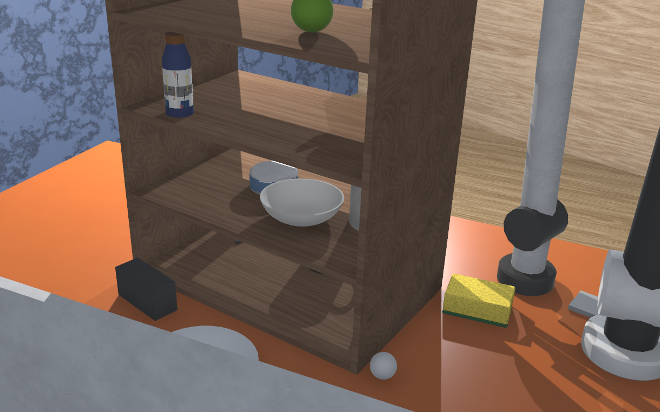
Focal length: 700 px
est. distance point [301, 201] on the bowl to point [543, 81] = 434 millimeters
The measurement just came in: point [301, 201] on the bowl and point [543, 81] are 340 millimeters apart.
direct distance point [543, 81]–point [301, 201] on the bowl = 340 millimeters
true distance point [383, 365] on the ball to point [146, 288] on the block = 315 millimeters
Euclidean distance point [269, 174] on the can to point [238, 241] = 166 millimeters
